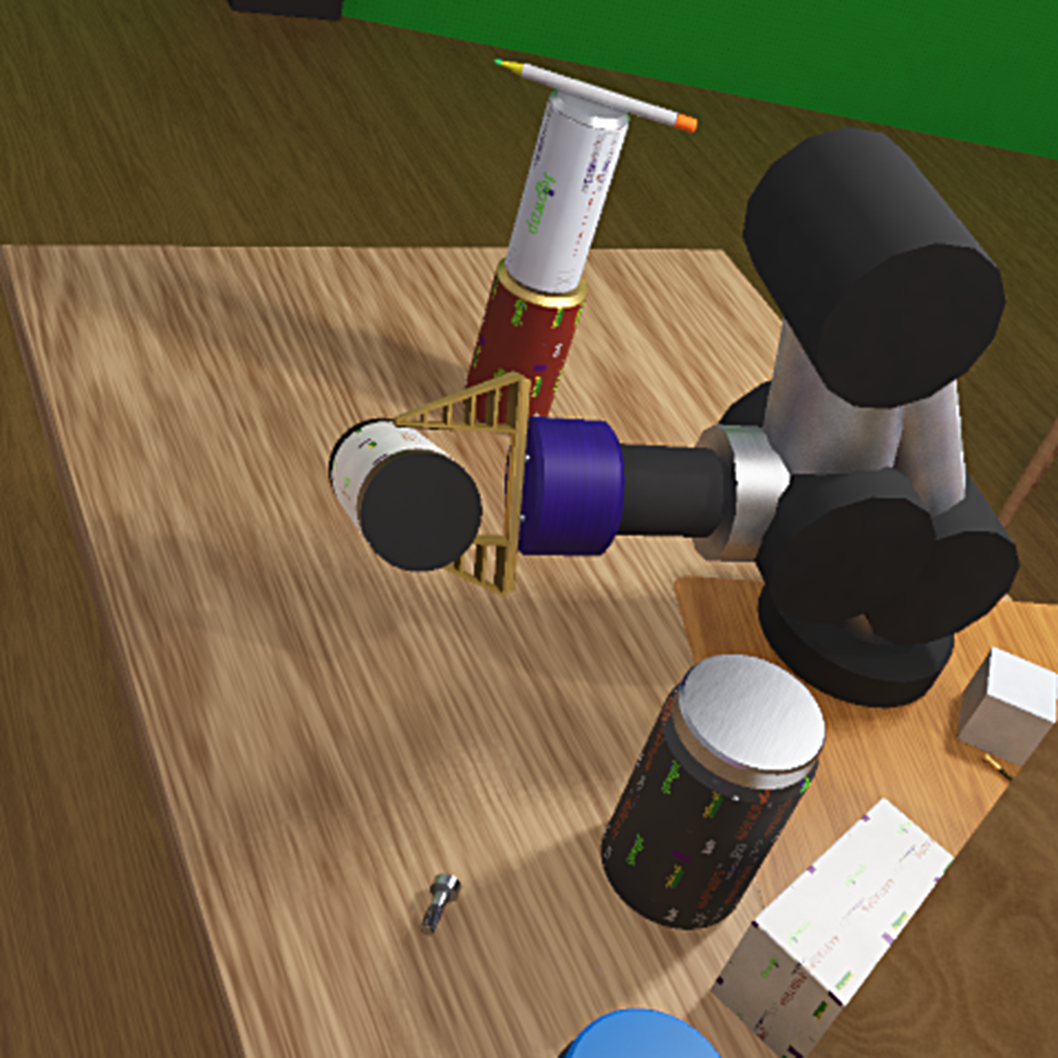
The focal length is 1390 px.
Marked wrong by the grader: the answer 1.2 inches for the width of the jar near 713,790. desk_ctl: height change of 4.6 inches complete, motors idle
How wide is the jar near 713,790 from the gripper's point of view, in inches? 3.2 inches
